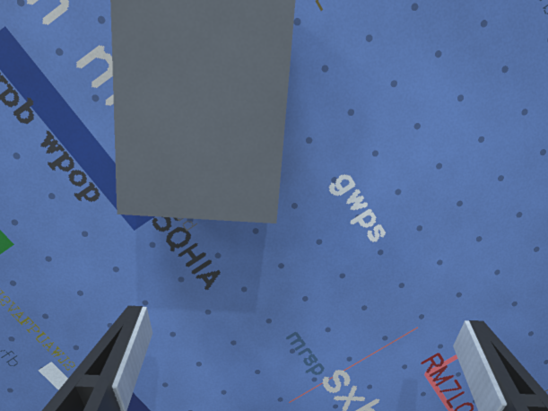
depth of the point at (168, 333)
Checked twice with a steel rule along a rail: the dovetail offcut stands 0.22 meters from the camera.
0.154 meters

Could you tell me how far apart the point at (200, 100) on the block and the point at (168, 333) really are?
0.097 meters

